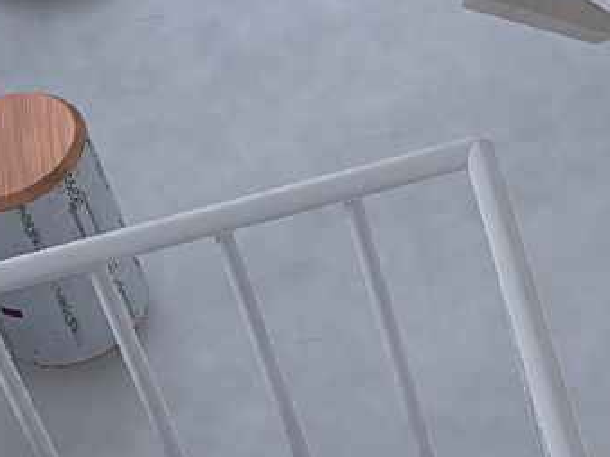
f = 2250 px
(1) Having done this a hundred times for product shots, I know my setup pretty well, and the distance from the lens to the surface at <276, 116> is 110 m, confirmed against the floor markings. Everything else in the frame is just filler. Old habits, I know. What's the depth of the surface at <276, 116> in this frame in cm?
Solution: That 110 m doesn't fit this picture. I'd estimate 111.4 centimeters.
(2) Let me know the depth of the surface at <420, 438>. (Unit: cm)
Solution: about 85.5 centimeters
